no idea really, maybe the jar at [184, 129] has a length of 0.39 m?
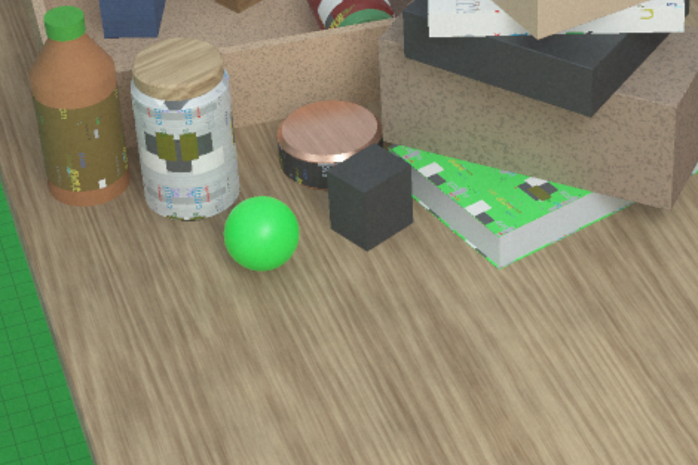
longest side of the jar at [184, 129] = 0.14 m
